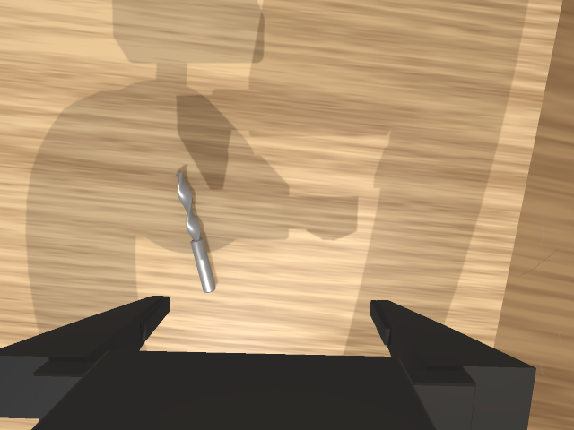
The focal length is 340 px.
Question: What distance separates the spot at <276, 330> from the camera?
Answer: about 225 mm

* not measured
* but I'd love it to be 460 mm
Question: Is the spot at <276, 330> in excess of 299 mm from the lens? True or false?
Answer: false

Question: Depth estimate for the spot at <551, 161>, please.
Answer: about 212 mm

